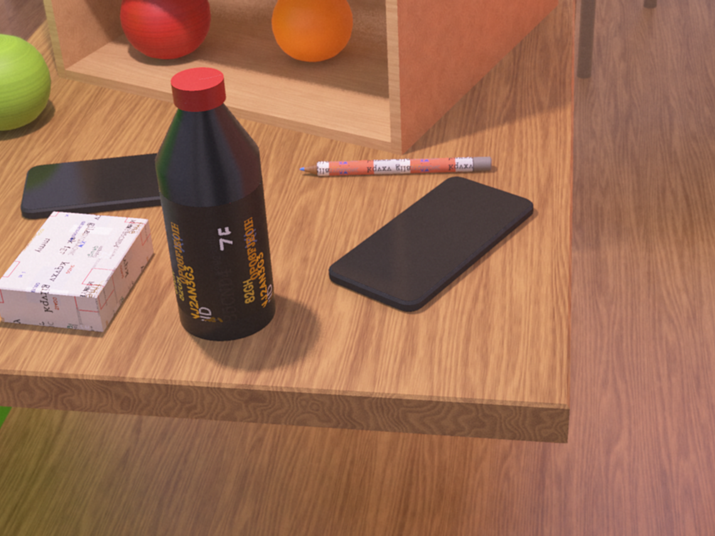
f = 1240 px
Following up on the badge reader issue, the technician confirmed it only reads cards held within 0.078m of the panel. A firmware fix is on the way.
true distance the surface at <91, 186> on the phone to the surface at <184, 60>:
0.217m
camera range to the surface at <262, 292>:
0.756m
